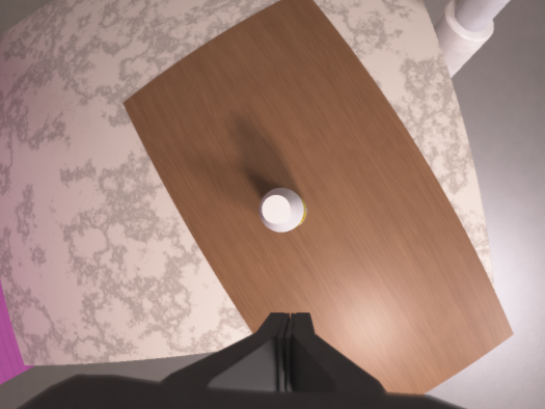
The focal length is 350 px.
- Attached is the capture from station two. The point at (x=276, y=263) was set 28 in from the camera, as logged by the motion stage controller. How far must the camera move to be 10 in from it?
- 18 in
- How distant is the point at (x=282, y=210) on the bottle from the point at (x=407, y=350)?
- about 17.1 in
